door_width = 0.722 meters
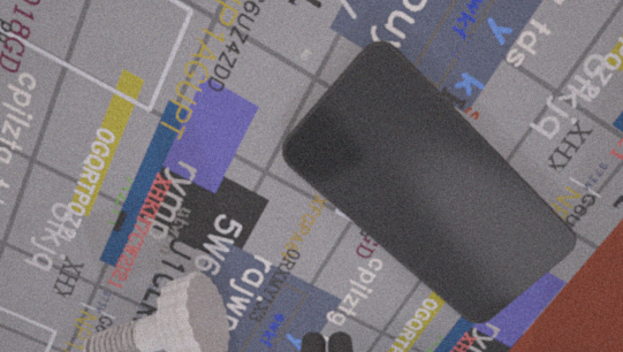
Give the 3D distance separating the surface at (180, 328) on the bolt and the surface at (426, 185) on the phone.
roughly 0.142 meters
